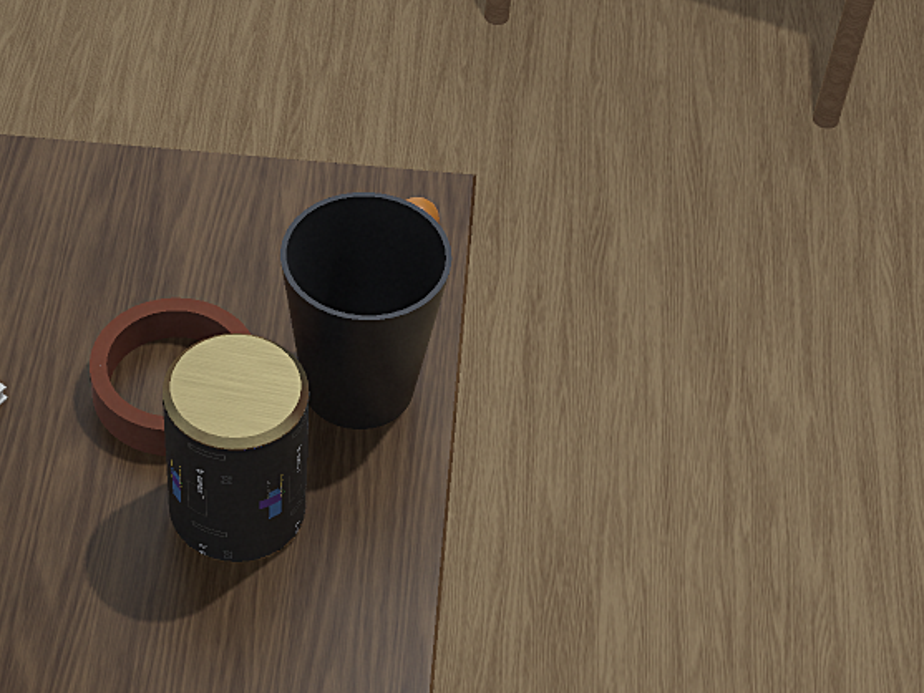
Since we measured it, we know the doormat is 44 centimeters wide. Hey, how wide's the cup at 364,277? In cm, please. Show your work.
Distance ≈ 111.7 cm
Edge pixels: (289, 310), (437, 310)
Size in the image = 437 - 289 = 148 px
Focal length ≈ 2140 px
True size = distance × size in the image / focal length = 111.7 × 148 / 2140 = 7.7 cm
